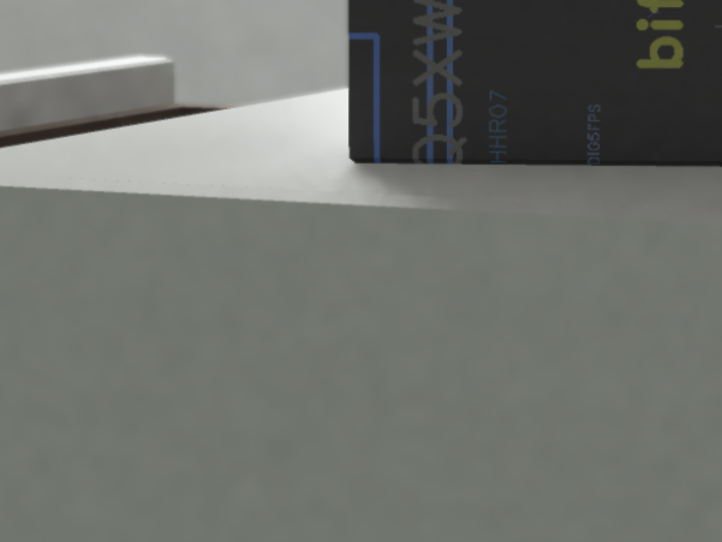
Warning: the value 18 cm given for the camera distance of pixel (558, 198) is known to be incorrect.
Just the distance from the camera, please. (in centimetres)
Around 31 cm.
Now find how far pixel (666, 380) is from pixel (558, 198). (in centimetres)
Roughly 3 cm.
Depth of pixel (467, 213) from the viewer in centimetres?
Around 30 cm.
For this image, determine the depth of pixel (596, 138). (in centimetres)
Its depth is about 35 cm.
